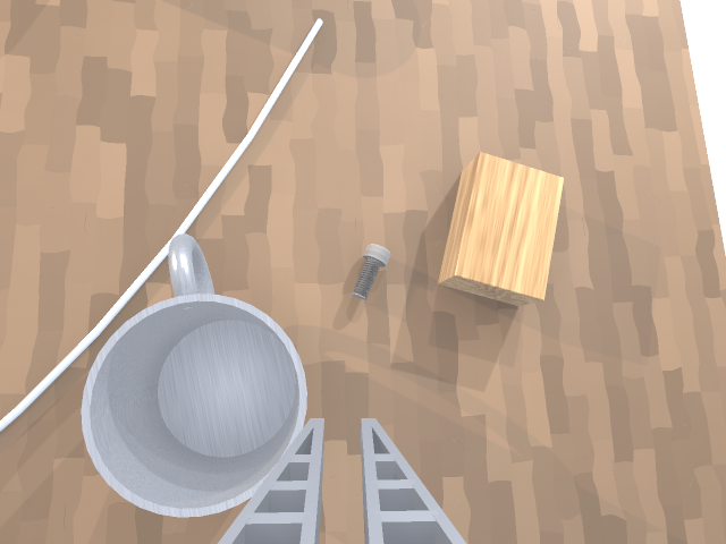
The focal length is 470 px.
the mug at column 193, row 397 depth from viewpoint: 26.7cm
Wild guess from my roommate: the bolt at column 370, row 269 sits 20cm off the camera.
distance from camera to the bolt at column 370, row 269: 28.8cm
